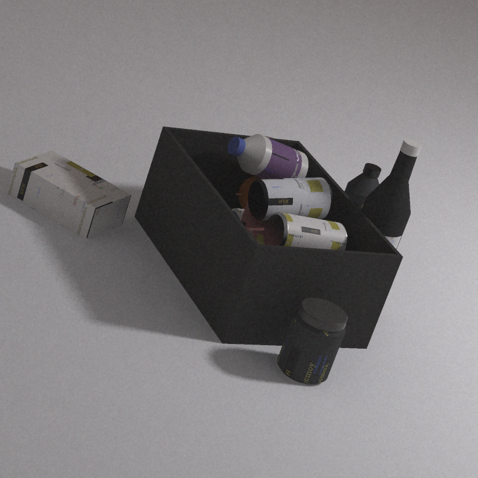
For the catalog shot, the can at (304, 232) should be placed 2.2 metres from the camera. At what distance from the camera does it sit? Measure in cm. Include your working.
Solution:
True span ≈ 13.3 cm
Edge pixels: (264, 228), (347, 233)
Apparent span = sqrt((347 - 264)^2 + (233 - 228)^2) = 83 px
Focal length ≈ 1690 px
Depth = focal length * true span / apparent span = 1690 * 13.3 / 83 = 270.8 cm
